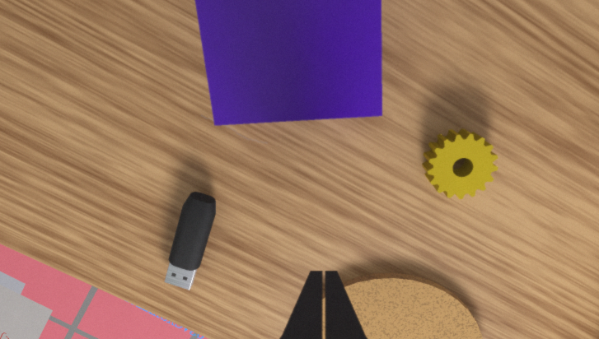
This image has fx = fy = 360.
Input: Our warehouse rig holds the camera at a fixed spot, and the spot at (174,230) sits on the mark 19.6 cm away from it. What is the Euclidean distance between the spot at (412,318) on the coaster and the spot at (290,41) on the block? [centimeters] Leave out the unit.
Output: 16.1
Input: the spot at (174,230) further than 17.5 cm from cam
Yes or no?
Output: yes
